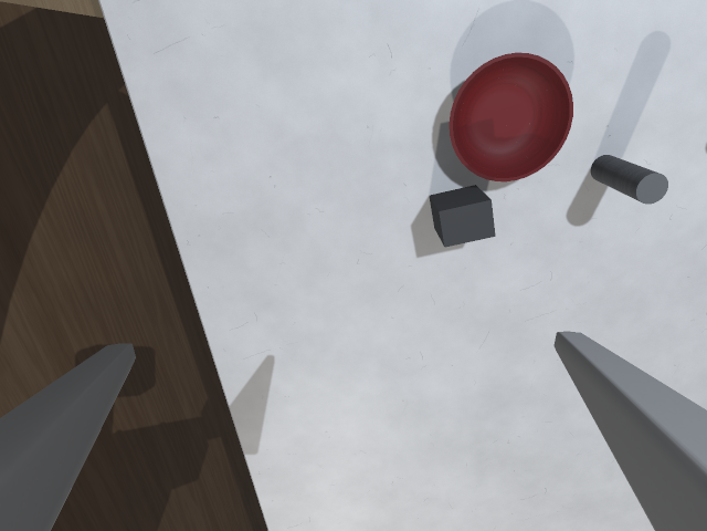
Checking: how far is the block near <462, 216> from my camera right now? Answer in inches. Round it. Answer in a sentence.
Its depth is about 15 in.
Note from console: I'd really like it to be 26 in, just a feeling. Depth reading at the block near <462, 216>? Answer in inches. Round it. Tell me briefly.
Estimated at 15 in.
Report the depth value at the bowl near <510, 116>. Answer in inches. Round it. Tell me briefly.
About 16 in.
